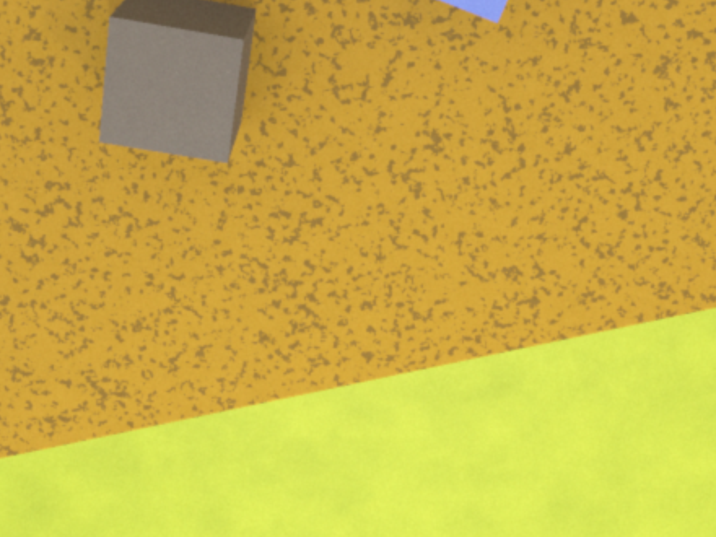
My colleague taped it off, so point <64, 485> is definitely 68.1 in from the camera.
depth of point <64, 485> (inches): 68.1
